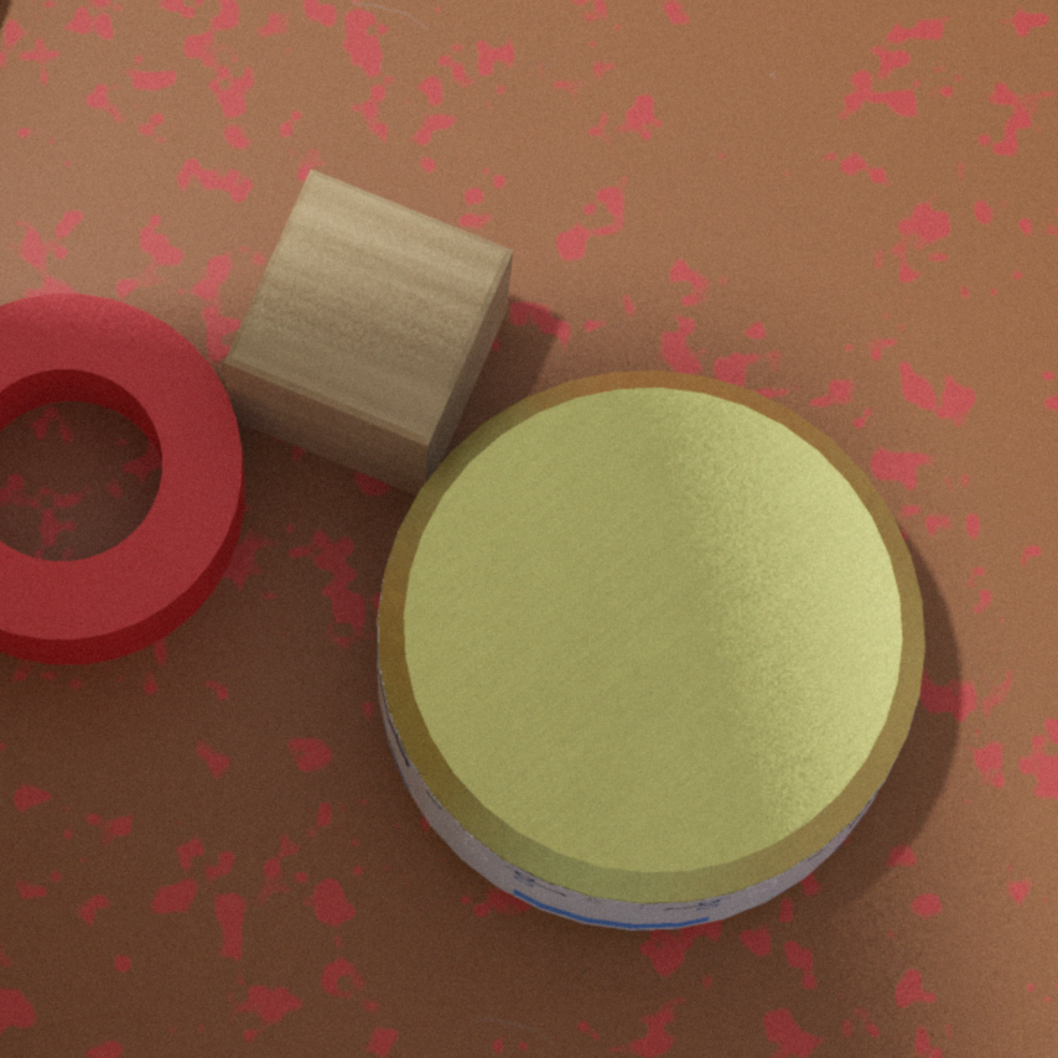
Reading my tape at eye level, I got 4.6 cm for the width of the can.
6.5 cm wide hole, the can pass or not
yes
